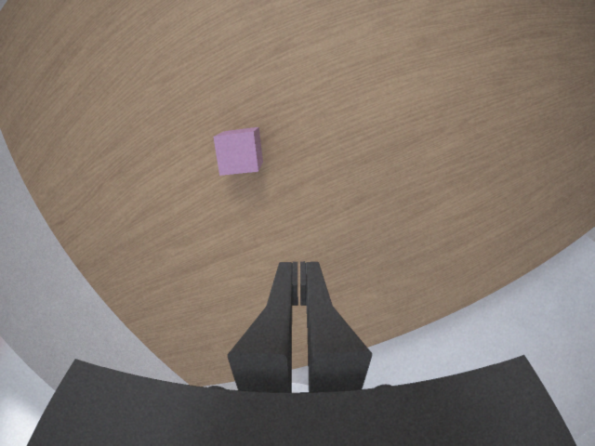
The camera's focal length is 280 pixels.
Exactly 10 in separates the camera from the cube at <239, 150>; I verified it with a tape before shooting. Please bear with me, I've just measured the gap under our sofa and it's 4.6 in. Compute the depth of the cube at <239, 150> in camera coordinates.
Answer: 10 in
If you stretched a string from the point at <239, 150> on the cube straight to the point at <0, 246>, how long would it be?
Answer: About 123.1 in
